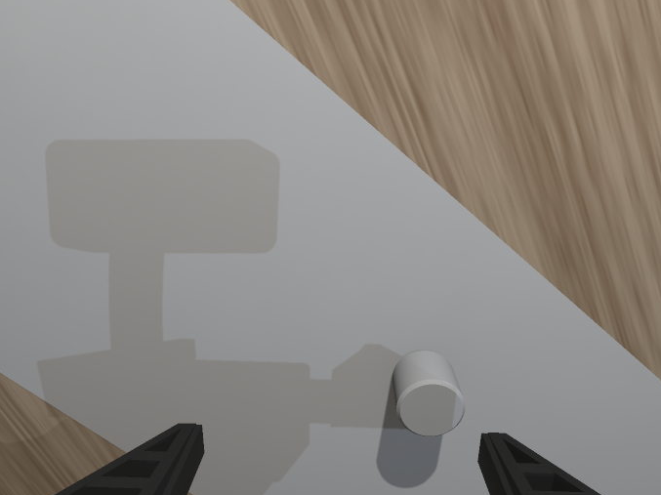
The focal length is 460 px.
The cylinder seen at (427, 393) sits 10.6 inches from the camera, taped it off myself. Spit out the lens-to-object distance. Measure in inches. It's 10.6 inches away.
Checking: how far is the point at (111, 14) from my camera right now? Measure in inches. The depth is 9.8 inches.
